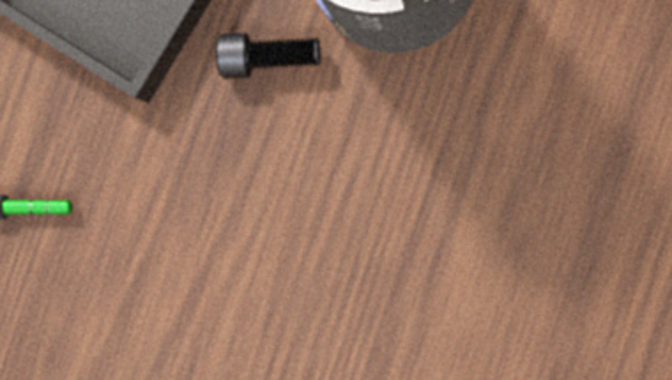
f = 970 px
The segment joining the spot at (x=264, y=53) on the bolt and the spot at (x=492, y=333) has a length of 143 millimeters.
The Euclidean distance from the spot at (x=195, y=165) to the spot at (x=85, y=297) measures 74 millimeters.
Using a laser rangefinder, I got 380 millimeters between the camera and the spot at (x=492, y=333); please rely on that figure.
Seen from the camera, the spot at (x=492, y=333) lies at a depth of 380 millimeters.
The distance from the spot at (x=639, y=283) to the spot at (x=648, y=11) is 105 millimeters.
